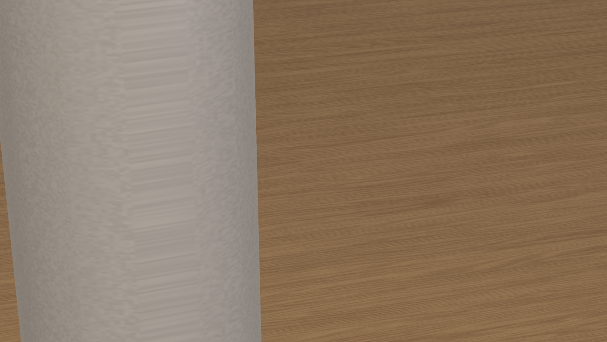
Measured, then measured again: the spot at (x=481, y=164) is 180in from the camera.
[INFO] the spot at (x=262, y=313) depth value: 143in
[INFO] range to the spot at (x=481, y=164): 180in
